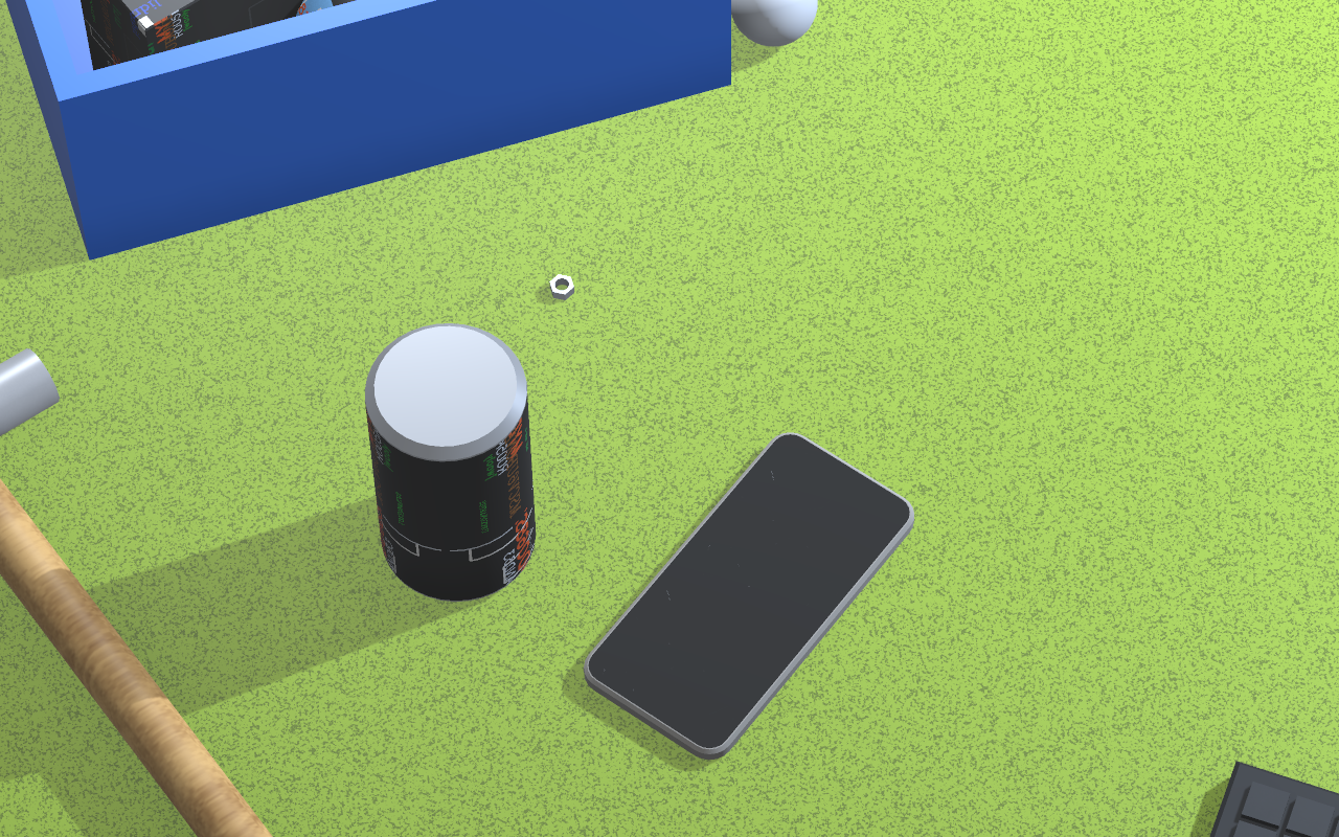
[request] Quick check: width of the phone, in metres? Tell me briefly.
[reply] The phone measures 0.07 m across.
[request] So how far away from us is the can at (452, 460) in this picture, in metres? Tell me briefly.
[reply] The depth of the can at (452, 460) is 1.96 m.
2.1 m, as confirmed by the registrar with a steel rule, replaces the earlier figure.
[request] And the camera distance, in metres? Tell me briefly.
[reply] The distance between the lens and the can at (452, 460) is 2.1 m.
